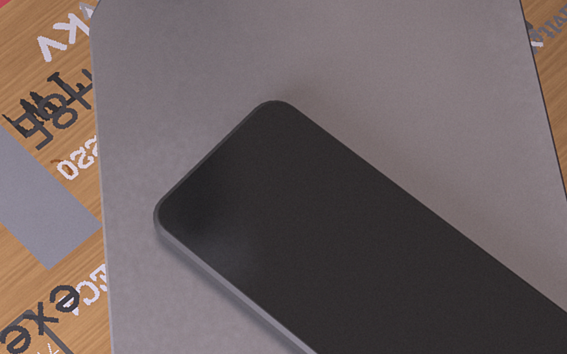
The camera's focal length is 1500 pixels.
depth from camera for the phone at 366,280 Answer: Approximately 20.2 in
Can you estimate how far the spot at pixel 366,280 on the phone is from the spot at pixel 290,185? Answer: Approximately 1.8 in
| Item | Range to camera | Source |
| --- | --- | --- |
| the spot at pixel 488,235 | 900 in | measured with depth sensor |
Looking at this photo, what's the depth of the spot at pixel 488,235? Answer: It looks closer to 20.9 in, so I'd double-check that 900 in.
